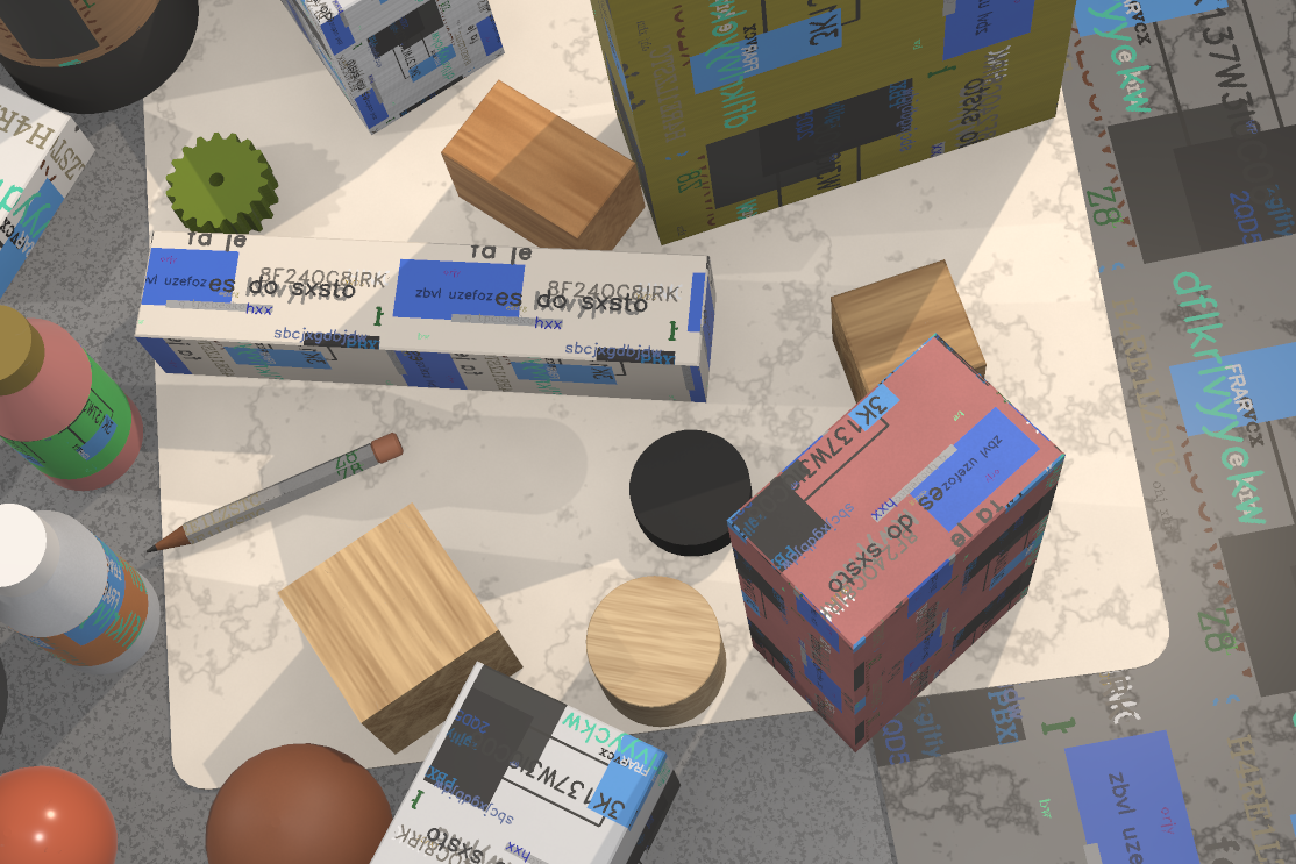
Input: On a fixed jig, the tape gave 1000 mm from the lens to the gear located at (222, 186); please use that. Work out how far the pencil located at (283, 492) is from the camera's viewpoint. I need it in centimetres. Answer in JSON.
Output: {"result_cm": 95.9}
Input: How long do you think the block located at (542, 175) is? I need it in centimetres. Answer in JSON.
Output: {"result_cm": 8.8}
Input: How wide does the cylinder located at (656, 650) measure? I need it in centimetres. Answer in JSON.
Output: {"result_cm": 5.5}
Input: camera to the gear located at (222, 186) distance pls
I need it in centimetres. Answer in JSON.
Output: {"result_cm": 100}
